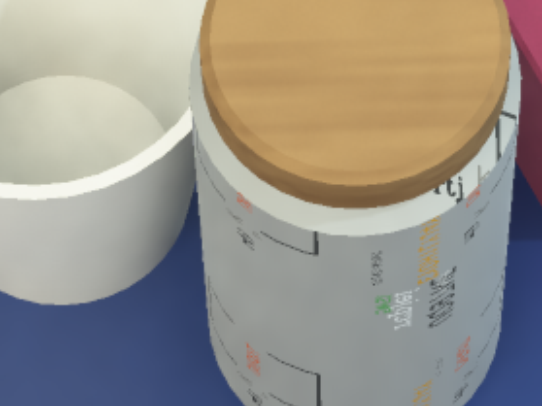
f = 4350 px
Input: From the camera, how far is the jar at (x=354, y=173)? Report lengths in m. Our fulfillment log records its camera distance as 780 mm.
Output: 0.78 m
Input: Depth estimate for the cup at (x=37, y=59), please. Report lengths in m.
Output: 0.936 m
